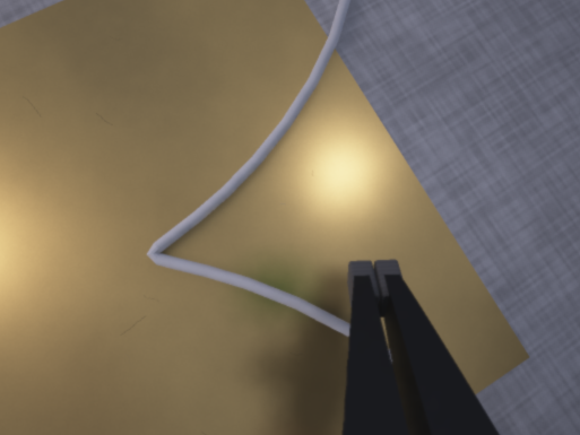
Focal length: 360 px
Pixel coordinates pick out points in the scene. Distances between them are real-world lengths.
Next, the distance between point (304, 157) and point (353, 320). The 3D distance between point (304, 157) and point (353, 320) comes to 9.4 cm.
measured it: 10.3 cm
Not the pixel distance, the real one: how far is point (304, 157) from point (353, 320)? Straight-line distance, point (304, 157) to point (353, 320): 10.3 cm.
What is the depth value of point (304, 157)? Seen from the camera, point (304, 157) lies at a depth of 19 cm.
